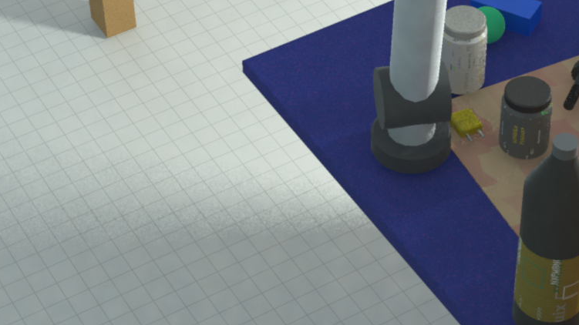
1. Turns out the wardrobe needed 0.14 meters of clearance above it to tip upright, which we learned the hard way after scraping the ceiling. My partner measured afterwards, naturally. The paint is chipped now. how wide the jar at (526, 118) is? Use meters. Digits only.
0.07
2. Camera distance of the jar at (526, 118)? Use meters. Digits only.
2.29
